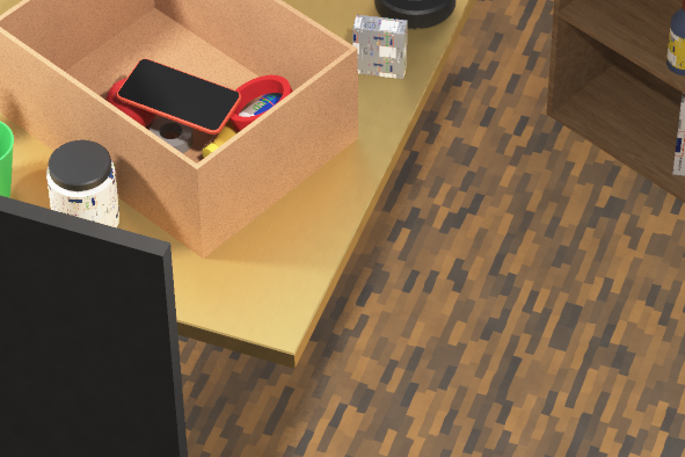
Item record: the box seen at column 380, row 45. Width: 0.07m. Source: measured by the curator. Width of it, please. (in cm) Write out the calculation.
Actual size ≈ 7.0 cm (your figure)
Answer: 7.0 cm
